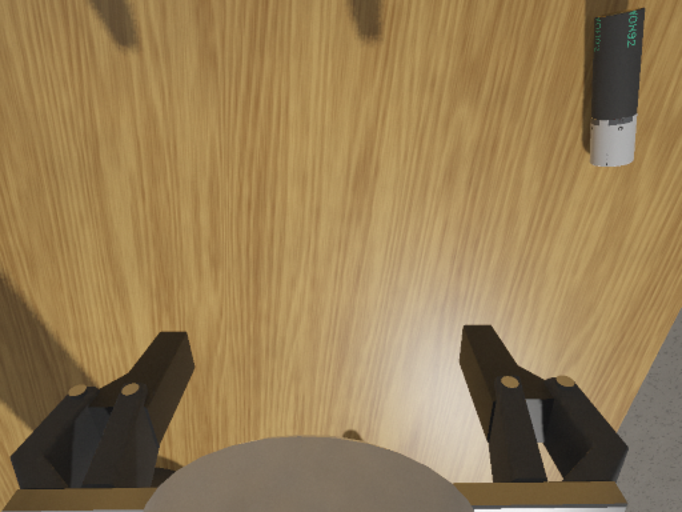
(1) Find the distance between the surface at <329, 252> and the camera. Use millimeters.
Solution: 248 millimetres.
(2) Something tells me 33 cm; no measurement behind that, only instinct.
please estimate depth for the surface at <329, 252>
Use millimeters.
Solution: 248 millimetres.
